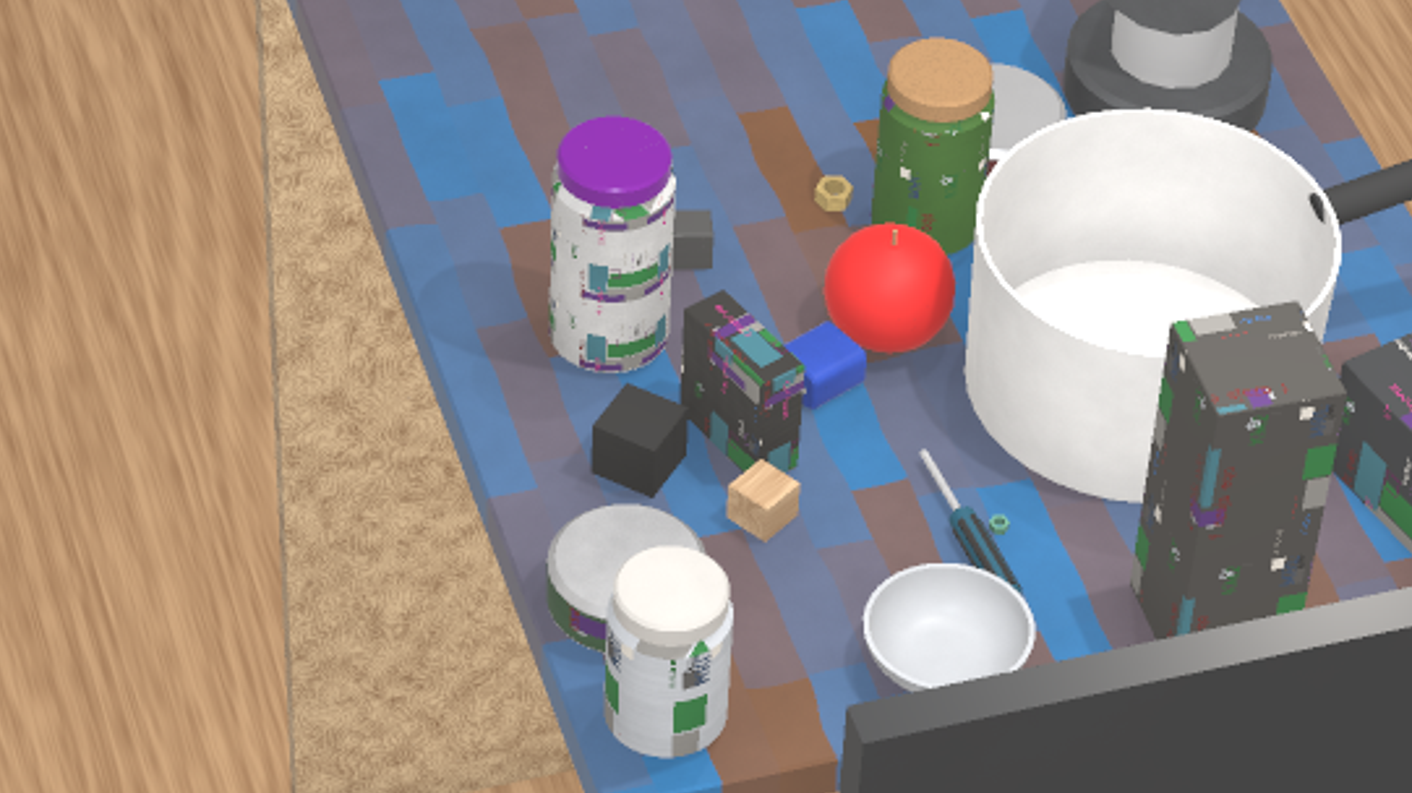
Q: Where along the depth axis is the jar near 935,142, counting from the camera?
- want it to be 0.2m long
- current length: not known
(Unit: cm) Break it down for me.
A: Real size ~ 11.0 cm
Endpoints: (923, 230), (944, 41)
Size in the image = sqrt((944 - 923)**2 + (230 - 41)**2) = 190 px
Focal length ~ 4440 px
Distance from the camera = focal length * real size / size in the image = 4440 * 11.0 / 190 = 257.1 cm
